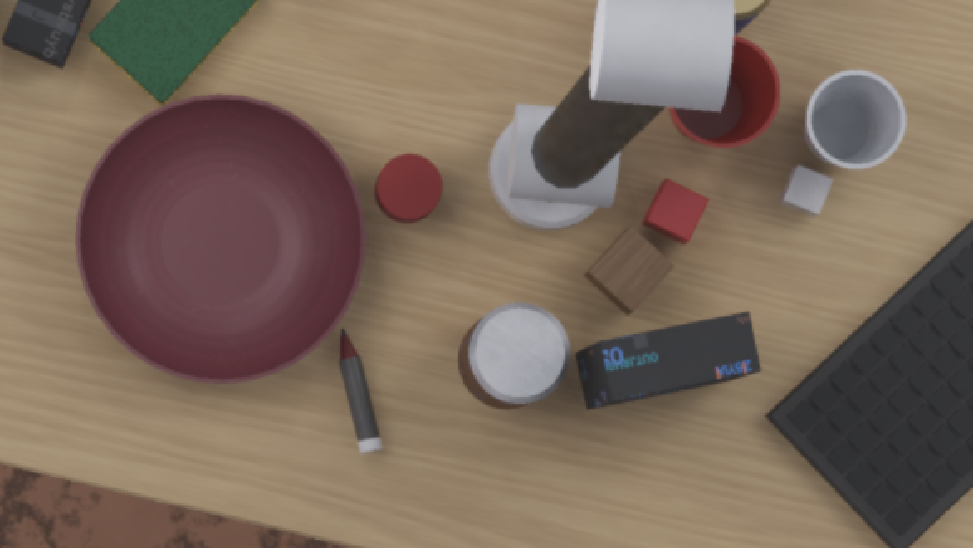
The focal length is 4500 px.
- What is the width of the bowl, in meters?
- 0.19 meters
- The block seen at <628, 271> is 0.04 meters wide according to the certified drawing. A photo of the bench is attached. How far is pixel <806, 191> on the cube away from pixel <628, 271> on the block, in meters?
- 0.13 meters
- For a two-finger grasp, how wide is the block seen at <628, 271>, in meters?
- 0.04 meters
